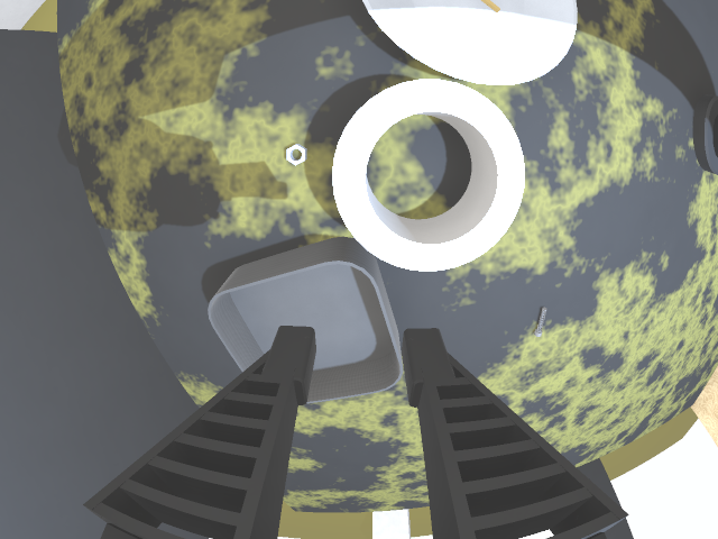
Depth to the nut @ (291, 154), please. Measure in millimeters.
197 mm

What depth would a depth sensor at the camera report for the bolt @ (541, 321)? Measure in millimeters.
254 mm

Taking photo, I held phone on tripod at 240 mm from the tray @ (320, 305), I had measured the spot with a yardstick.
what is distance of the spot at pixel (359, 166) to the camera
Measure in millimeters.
150 mm

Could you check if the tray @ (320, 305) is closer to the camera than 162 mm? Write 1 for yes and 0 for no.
0

